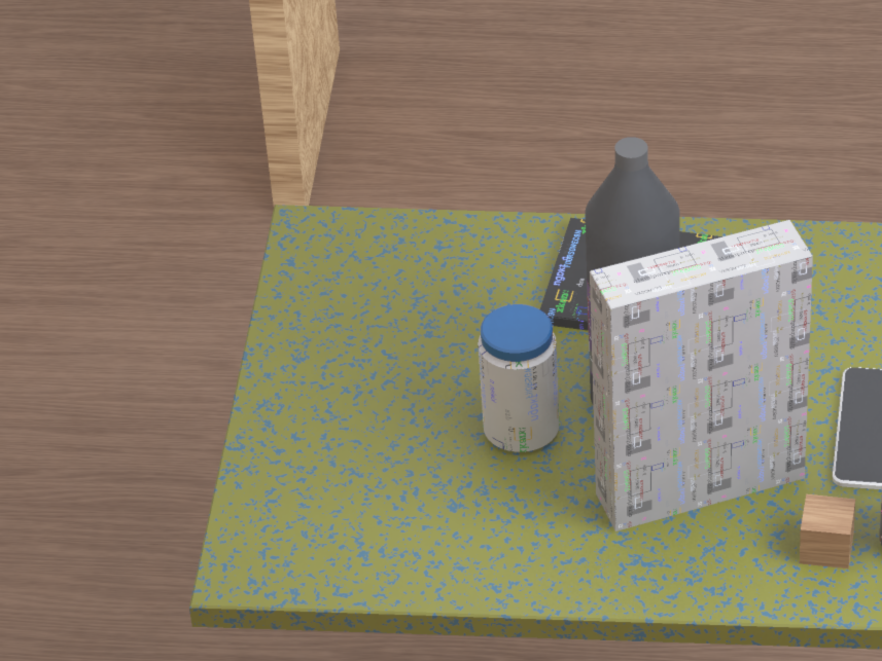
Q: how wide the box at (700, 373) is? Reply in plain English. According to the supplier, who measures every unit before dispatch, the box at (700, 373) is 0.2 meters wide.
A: 0.2 meters
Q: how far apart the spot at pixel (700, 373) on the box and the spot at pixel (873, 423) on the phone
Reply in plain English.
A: Straight line: 0.26 meters.
